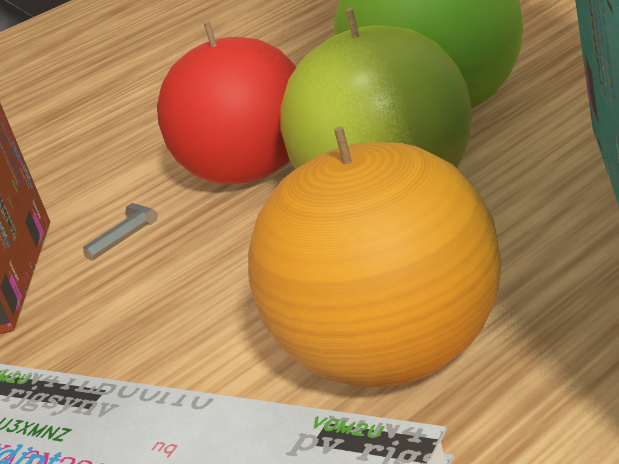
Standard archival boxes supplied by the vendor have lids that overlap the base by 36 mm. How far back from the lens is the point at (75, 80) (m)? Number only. 0.629
